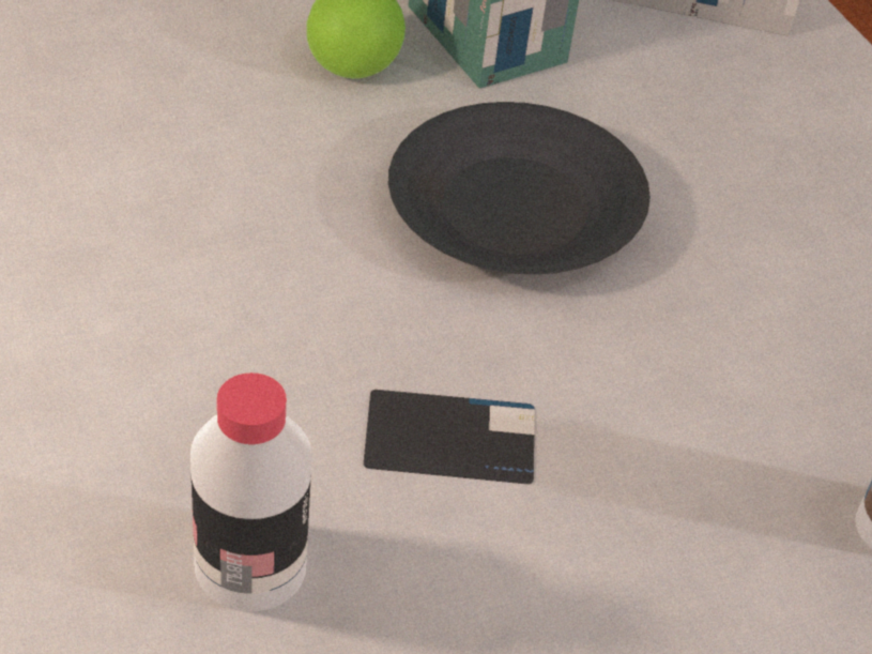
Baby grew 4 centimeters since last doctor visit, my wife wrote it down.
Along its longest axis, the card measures 9 centimeters.
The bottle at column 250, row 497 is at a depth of 72 centimeters.
